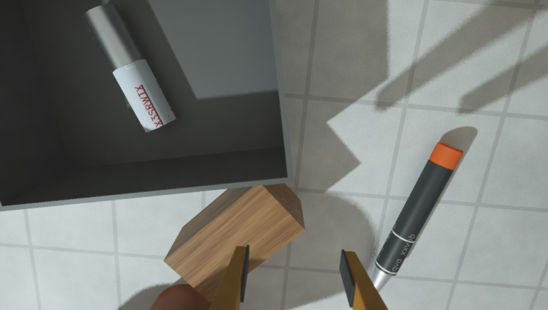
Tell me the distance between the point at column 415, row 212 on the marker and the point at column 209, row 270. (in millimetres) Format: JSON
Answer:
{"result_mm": 125}
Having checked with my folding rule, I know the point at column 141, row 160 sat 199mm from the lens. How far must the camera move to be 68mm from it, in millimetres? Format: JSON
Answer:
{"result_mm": 131}
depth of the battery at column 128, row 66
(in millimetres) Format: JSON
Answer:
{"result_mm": 166}
